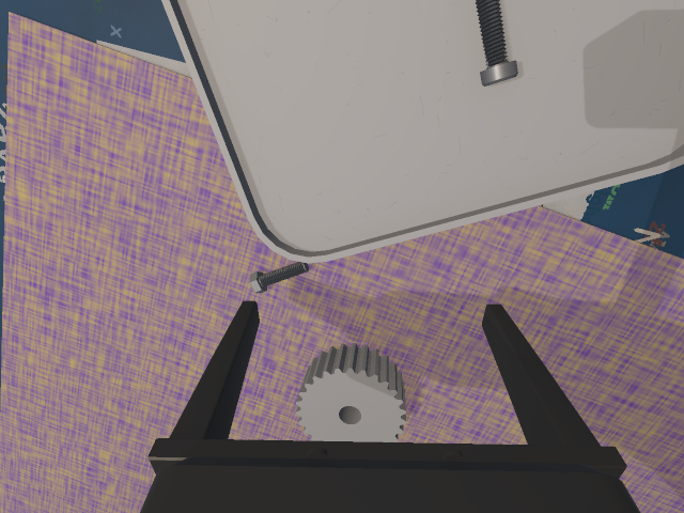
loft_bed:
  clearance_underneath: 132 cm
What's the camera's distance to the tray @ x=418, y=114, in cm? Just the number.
15.3
